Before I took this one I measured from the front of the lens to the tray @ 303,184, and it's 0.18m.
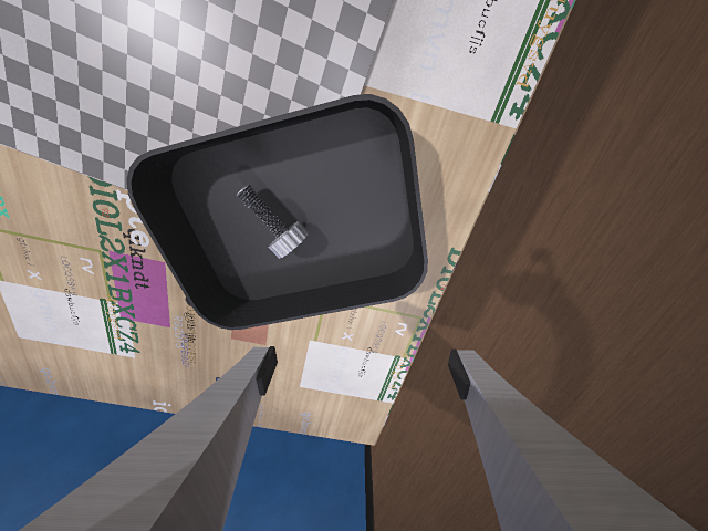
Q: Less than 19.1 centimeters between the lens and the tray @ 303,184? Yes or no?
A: Yes.
